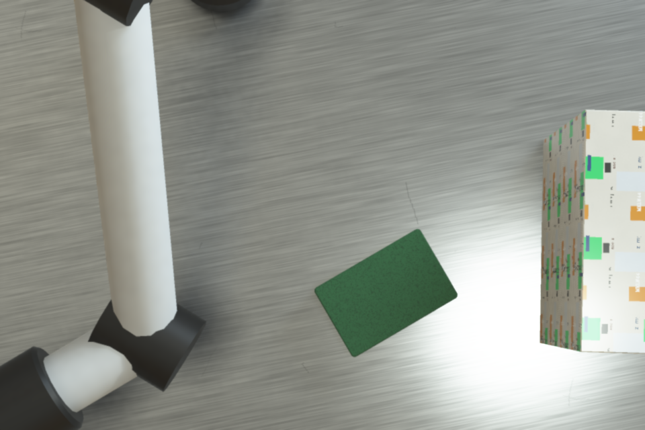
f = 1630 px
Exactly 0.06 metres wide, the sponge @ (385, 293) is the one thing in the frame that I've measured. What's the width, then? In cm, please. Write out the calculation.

Real span ≈ 6.0 cm, as given
No estimate is needed, so the answer is 6.0 cm.
